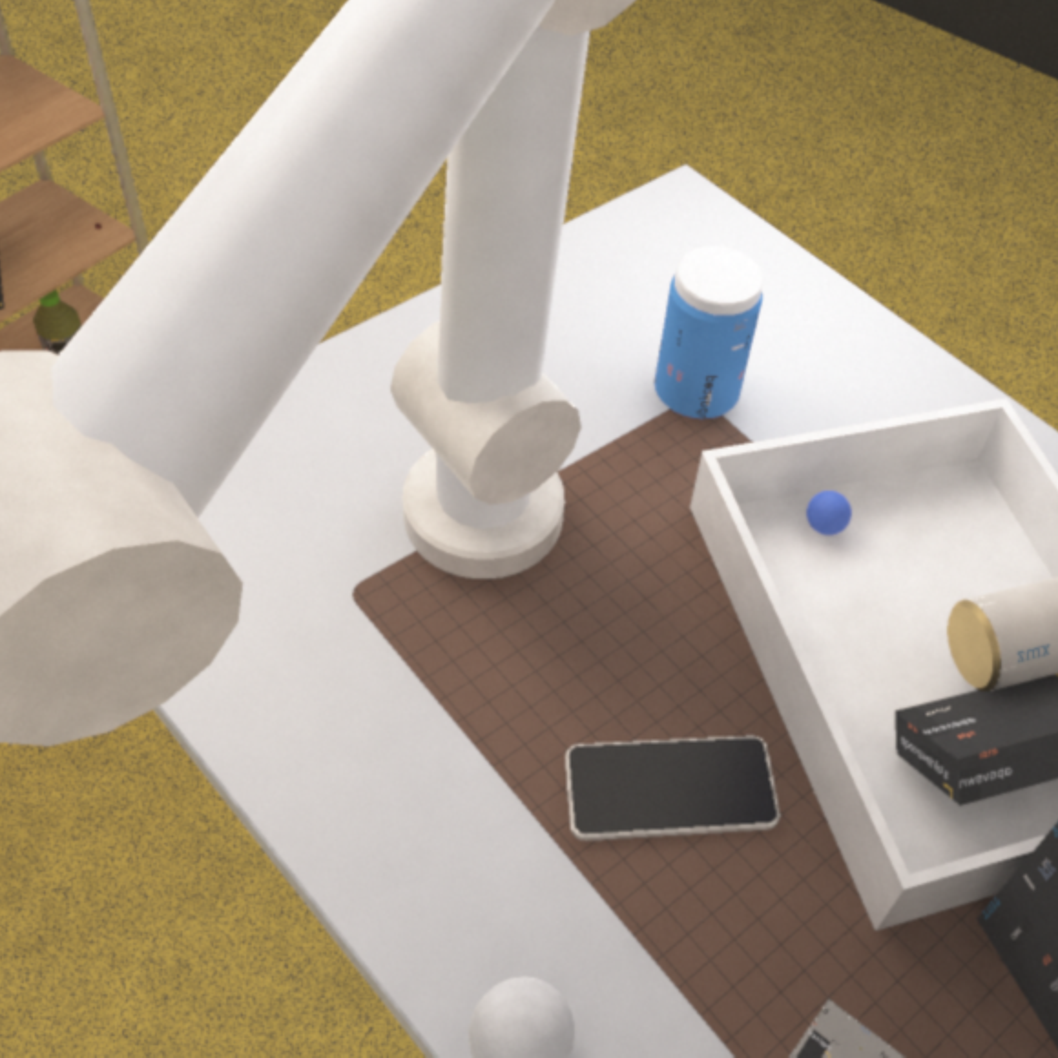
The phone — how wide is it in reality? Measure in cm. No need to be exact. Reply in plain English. My estimate is 7 cm.
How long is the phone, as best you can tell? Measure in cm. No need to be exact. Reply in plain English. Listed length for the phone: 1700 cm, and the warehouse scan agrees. That 1700 cm doesn't fit this picture. I'd estimate 16 cm.
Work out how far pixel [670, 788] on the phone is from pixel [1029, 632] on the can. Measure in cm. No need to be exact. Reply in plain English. The distance is about 30 cm.
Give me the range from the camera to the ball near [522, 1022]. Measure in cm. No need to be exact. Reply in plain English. Close to 76 cm.
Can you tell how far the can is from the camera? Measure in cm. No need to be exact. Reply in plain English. 96 cm, roughly.
